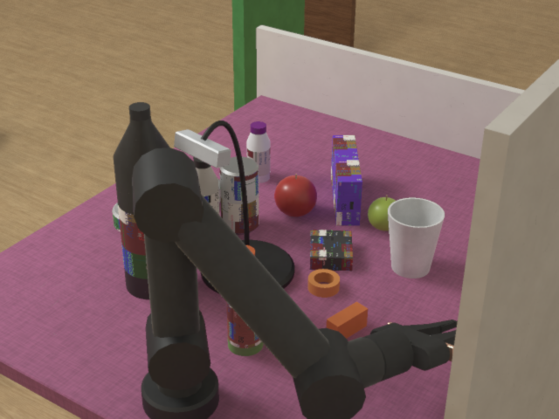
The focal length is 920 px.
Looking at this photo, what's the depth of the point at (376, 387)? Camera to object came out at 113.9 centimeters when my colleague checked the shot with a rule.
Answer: 113.9 centimeters
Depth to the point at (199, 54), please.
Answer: 384.3 centimeters
